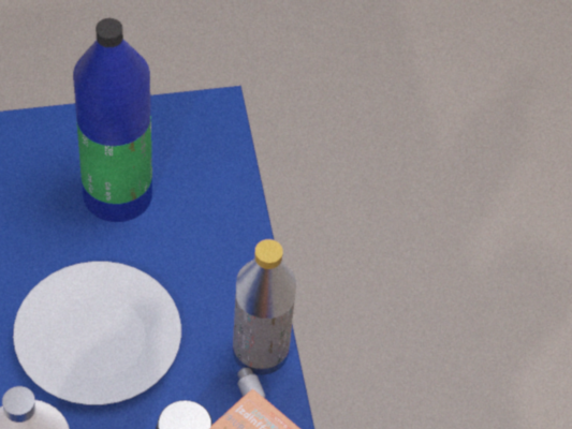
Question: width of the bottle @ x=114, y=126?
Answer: 0.09 metres

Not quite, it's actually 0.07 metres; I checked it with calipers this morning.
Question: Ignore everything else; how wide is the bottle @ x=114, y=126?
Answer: 0.07 metres

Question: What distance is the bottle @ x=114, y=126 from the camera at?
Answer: 1.52 metres

